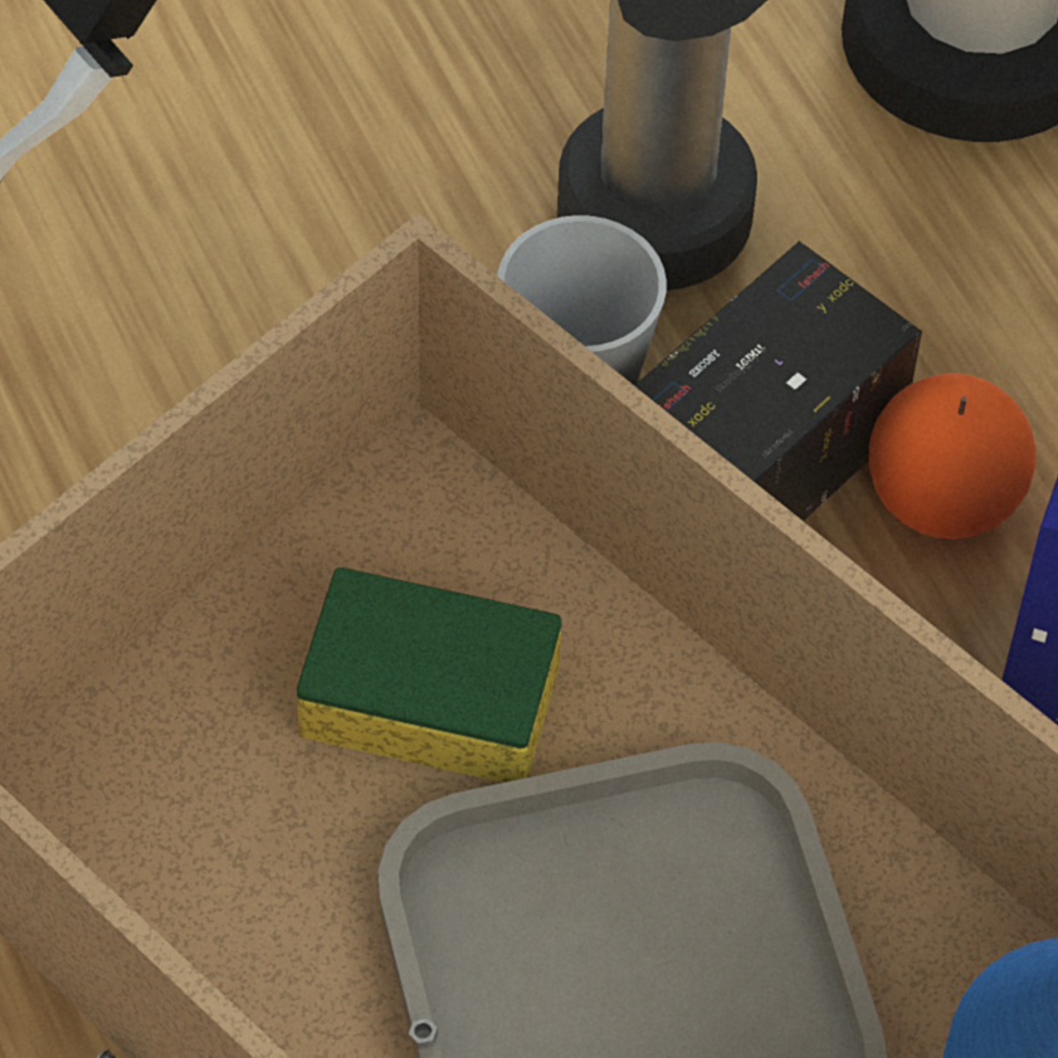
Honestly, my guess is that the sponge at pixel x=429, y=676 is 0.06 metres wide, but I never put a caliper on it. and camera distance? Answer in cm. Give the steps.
Real span ~ 9.8 cm
Edge pixels: (309, 649), (548, 702)
Span in the image = sqrt((548 - 309)**2 + (702 - 649)**2) = 245 px
Focal length ~ 3690 px
Distance = focal length * real span / span in the image = 3690 * 9.8 / 245 = 147.6 cm
